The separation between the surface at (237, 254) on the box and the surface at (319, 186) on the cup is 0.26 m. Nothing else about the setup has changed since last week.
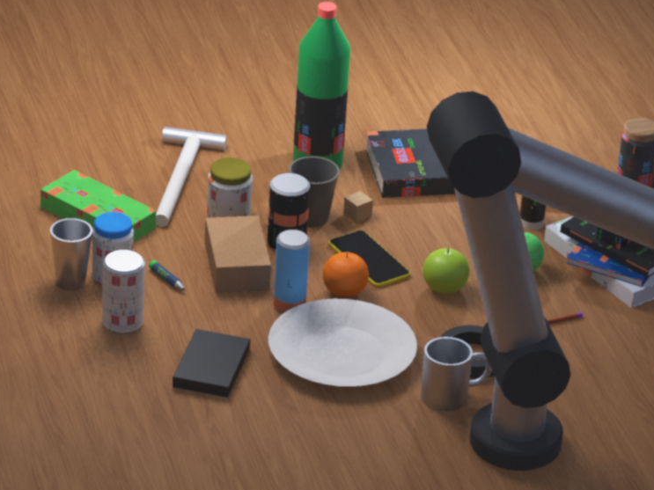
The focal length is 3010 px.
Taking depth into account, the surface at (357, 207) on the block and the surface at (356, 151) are 0.29 m apart.
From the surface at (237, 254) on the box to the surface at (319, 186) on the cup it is 0.26 m.
